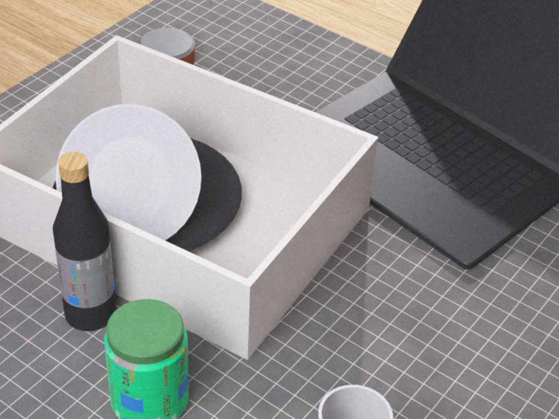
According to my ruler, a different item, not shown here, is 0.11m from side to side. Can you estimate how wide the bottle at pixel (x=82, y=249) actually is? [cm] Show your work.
Depth ≈ 116.5 cm
Opposite edges: (55, 244), (109, 238)
Size in the image = √((109 - 55)² + (244 - 238)²) = 54 px
Focal length ≈ 1080 px
Physical size = depth · size in the image / focal length = 116.5 · 54 / 1080 = 5.8 cm
